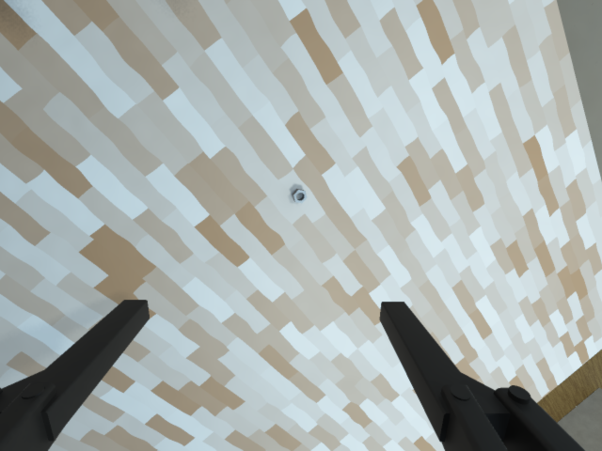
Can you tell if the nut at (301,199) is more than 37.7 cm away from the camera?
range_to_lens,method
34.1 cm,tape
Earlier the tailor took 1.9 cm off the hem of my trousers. No.
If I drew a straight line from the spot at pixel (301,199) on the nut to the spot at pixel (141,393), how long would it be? 30.4 cm.
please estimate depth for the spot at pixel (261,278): 36.2 cm.
